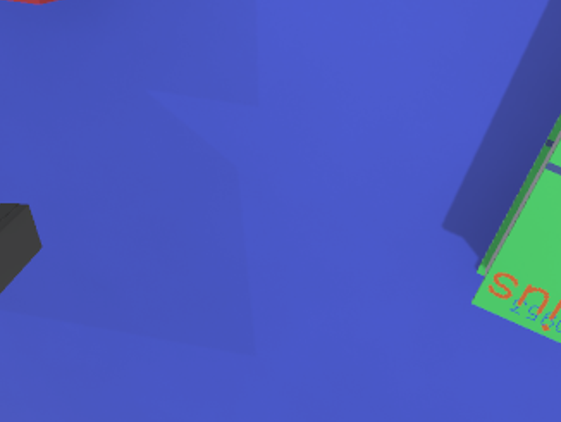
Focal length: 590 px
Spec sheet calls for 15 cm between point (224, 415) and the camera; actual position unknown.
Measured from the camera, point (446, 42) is 11.6 cm away.
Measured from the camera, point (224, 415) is 20.3 cm away.
